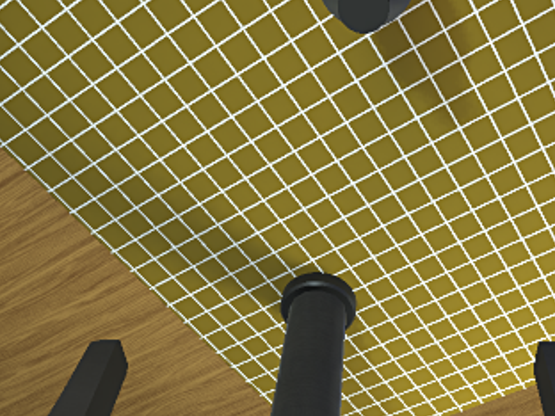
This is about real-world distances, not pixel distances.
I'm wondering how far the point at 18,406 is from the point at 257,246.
The distance is about 61 inches.
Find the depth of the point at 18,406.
Estimated at 79 inches.
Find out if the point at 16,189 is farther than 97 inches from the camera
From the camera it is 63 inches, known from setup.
no
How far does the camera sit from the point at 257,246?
Depth: 30 inches.
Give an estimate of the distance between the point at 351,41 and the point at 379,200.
Straight line: 7 inches.
